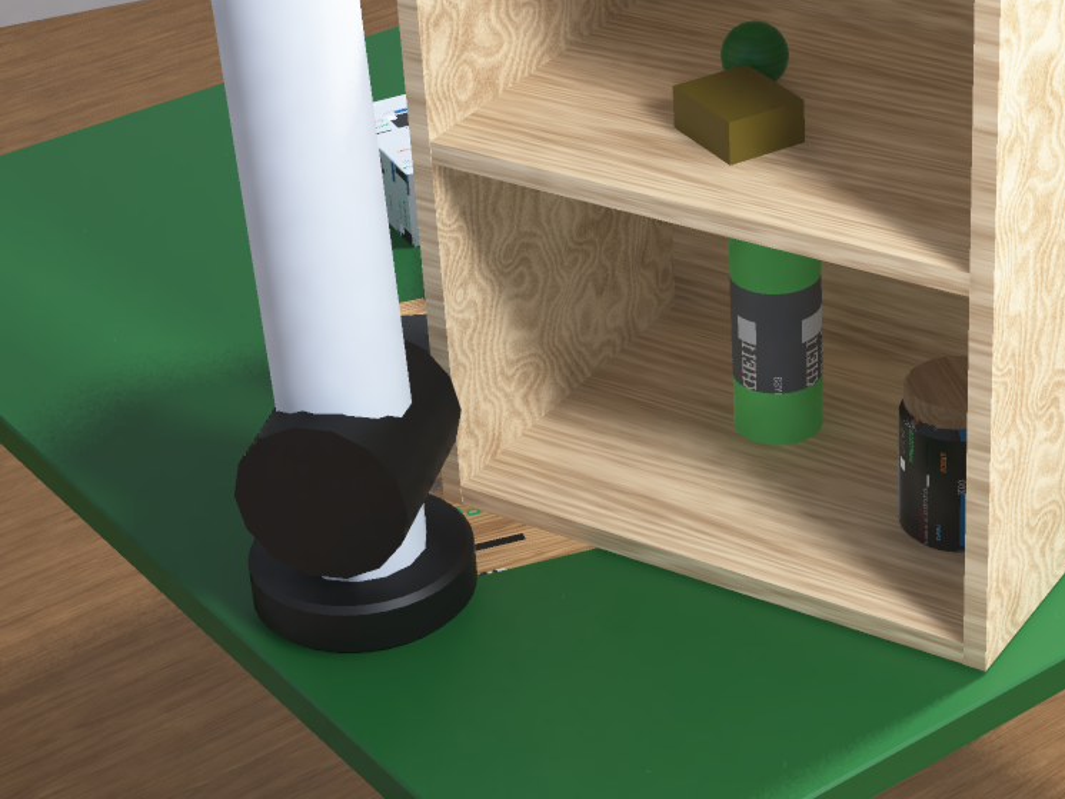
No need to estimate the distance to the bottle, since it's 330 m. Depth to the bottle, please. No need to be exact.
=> I think there's been a mix-up: it looks like 1.8 m, not 330 m.
